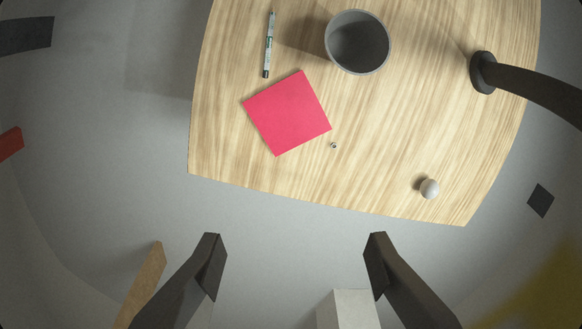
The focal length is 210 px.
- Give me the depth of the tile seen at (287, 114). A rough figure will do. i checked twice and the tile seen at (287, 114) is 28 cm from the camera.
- 28 cm.
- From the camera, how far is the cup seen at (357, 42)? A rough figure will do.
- 24 cm.
